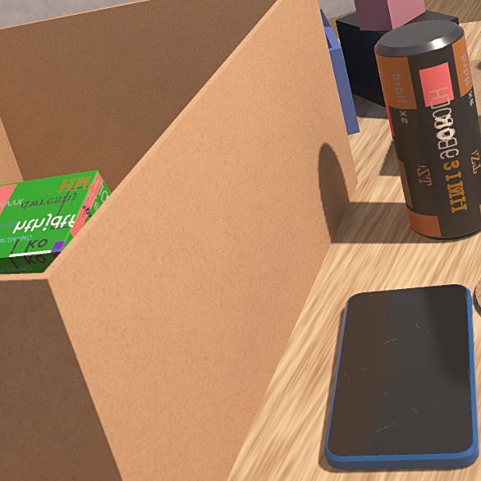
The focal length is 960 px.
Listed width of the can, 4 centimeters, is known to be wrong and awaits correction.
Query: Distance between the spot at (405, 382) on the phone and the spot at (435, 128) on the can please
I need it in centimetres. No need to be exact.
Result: 17
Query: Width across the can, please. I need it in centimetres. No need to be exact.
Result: 5
